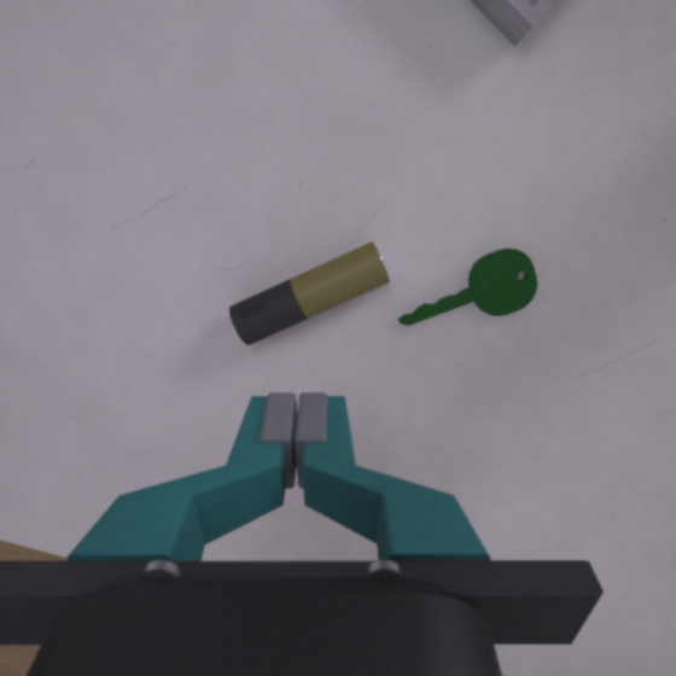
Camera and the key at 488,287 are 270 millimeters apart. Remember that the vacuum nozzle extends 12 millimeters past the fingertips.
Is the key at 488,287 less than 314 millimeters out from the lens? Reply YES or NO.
YES.

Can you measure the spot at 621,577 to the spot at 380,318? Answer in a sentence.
A string stretched from the spot at 621,577 to the spot at 380,318 would measure 256 millimeters.

